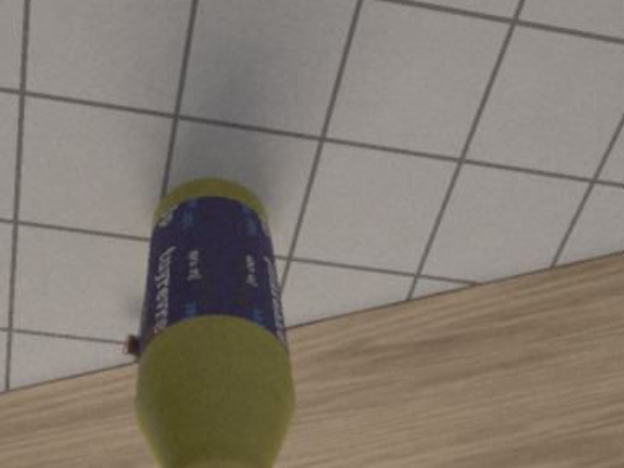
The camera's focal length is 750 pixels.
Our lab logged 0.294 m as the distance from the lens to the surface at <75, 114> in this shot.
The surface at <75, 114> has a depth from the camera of 0.294 m.
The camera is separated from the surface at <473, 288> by 0.367 m.
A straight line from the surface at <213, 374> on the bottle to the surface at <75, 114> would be 0.131 m long.
